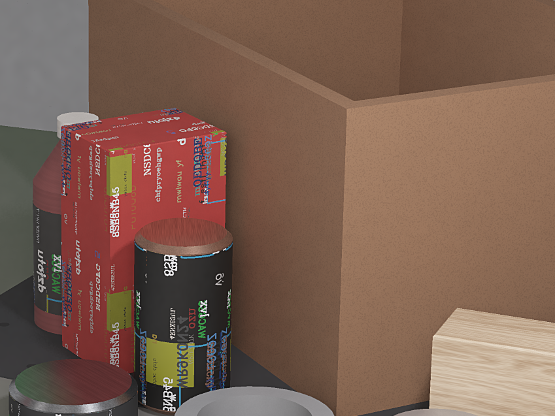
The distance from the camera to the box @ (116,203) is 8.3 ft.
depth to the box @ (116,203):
8.3 ft
